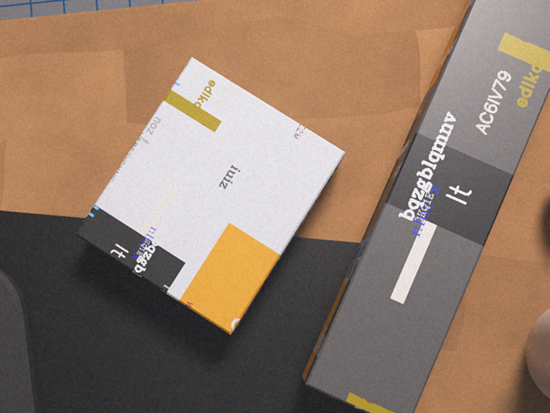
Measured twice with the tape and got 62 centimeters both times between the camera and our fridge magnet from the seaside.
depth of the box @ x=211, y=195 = 33 centimeters
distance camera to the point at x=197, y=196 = 33 centimeters
